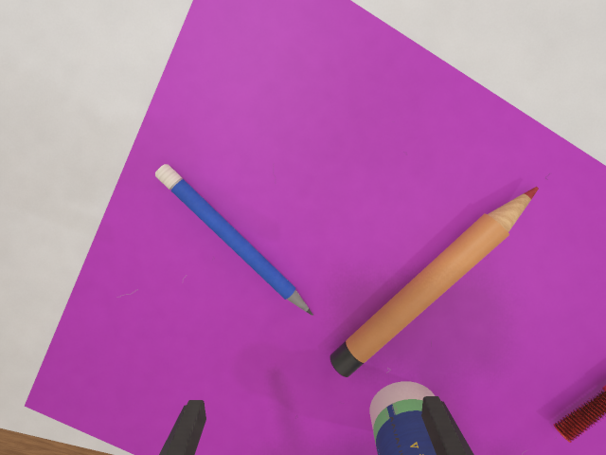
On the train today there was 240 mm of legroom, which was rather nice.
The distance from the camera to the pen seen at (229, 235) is 188 mm.
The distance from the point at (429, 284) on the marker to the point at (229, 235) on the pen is 109 mm.
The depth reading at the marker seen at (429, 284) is 186 mm.
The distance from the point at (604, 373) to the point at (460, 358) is 89 mm.
